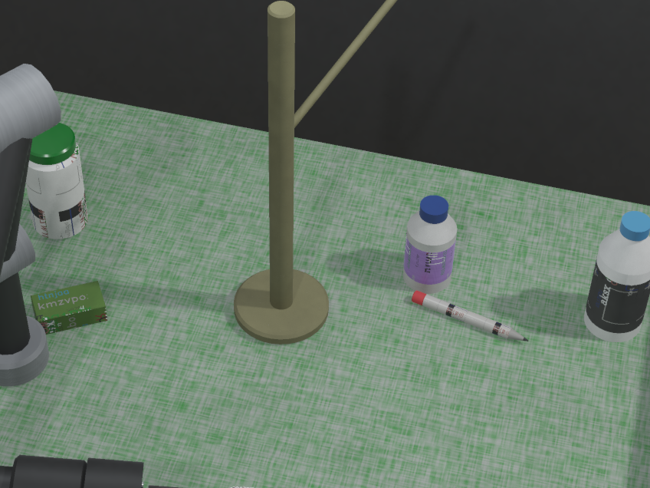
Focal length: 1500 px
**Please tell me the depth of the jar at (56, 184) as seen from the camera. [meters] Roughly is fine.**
1.6 m.

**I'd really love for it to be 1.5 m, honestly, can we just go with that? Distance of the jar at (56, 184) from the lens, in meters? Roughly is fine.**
1.6 m.

